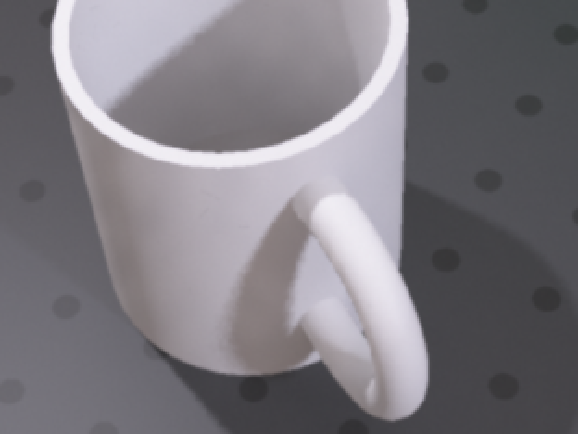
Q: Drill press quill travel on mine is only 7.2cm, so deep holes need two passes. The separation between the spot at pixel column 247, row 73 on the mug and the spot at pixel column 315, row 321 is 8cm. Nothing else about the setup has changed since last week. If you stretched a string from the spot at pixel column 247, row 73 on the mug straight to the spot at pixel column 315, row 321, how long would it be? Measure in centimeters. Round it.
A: 8
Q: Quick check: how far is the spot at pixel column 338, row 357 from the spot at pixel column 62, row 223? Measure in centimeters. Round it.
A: 10
